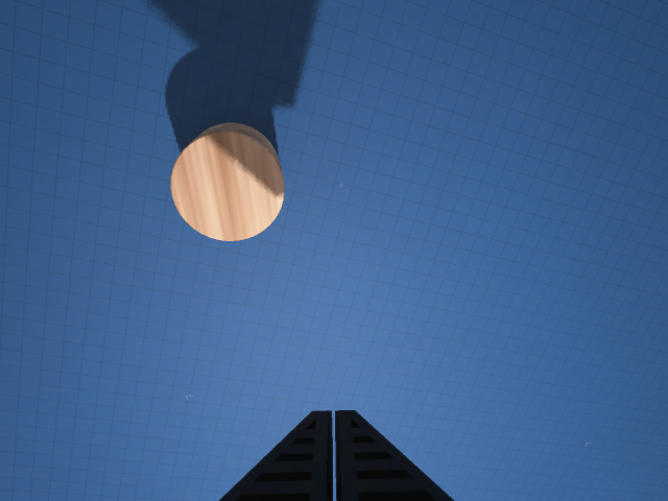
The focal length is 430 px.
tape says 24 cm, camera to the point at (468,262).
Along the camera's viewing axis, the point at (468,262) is 24 cm out.
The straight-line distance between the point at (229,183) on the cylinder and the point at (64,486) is 22 cm.
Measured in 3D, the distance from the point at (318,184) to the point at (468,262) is 9 cm.
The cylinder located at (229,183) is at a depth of 17 cm.
